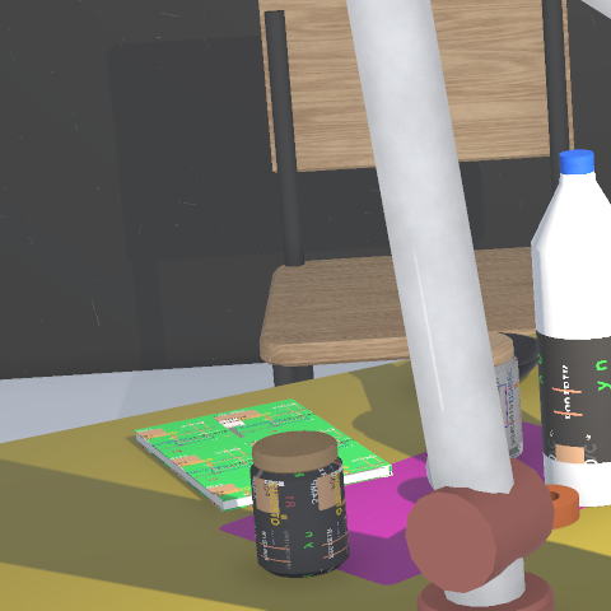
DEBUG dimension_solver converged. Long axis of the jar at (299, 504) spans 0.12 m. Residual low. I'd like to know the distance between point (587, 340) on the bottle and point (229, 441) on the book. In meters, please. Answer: 0.42 m
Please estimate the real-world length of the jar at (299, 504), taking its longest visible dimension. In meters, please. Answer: 0.12 m
